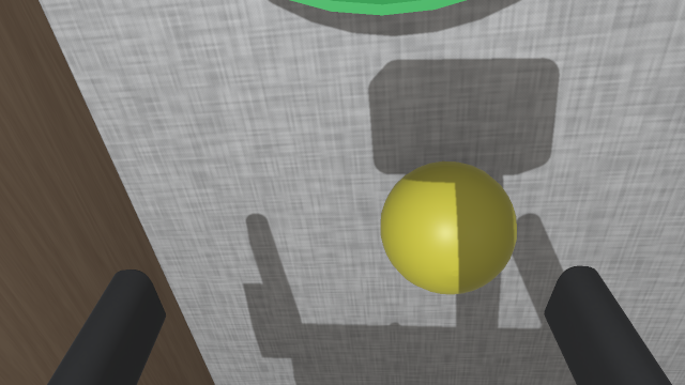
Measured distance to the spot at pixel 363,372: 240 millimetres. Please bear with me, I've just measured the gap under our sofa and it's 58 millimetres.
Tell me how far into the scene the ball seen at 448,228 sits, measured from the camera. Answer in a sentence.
The ball seen at 448,228 has a depth from the camera of 125 millimetres.

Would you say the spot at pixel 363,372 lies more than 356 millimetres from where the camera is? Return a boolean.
false

